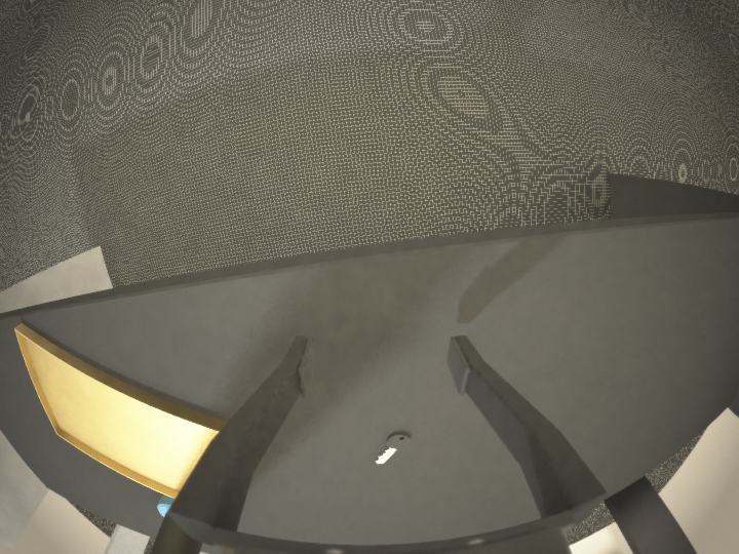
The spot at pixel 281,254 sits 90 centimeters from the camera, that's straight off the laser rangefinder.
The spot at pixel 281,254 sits 90 centimeters from the camera.
